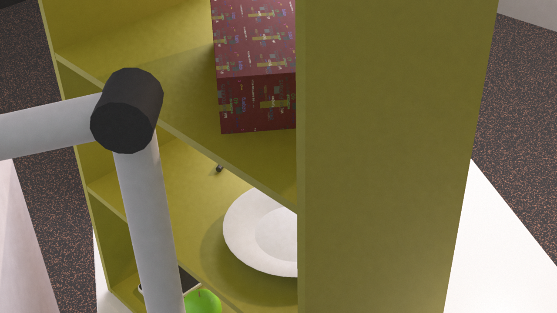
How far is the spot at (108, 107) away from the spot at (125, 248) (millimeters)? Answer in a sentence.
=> The 3D distance between the spot at (108, 107) and the spot at (125, 248) comes to 605 millimeters.
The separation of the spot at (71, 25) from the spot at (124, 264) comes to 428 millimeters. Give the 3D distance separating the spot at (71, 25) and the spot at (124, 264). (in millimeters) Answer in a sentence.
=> Measured in 3D, the distance from the spot at (71, 25) to the spot at (124, 264) is 428 millimeters.
